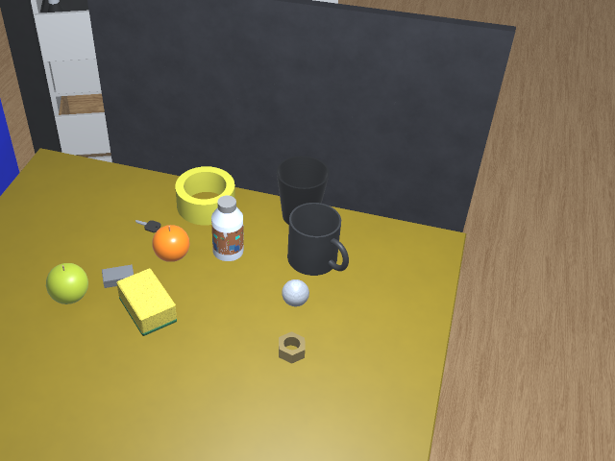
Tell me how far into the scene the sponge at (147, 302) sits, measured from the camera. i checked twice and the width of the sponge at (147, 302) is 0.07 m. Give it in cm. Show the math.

Physical size = 7.0 cm (given)
Endpoints: (129, 312), (165, 290)
Apparent size = √((165 − 129)² + (312 − 290)²) = 42 px
Focal length ≈ 770 px
Distance from the camera = focal length × physical size ÷ apparent size = 770 × 7.0 ÷ 42 = 128.3 cm
